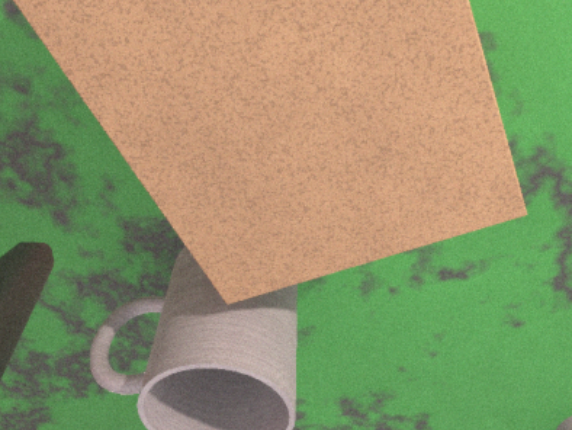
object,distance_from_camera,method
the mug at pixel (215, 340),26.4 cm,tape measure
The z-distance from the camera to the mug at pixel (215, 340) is 26.4 cm.
